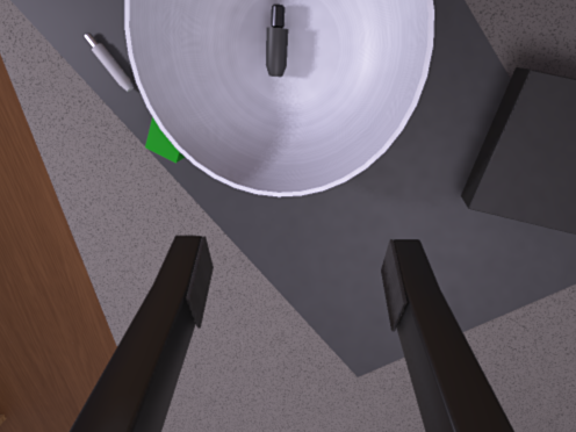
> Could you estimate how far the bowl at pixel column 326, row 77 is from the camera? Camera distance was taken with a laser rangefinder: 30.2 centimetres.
30.2 centimetres
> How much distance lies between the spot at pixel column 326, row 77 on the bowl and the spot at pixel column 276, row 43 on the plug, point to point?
~4.7 centimetres
